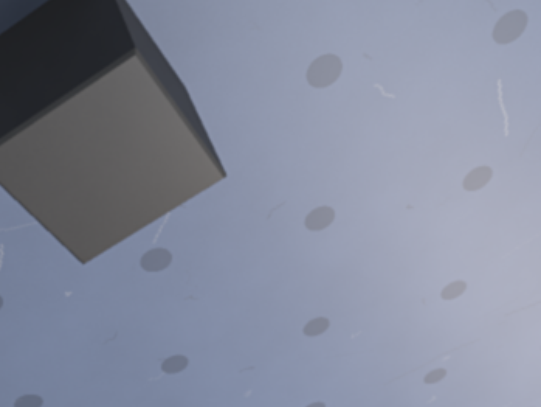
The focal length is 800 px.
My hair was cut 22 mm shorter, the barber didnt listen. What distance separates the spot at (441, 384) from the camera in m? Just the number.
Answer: 0.337
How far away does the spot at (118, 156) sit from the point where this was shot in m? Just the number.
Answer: 0.163
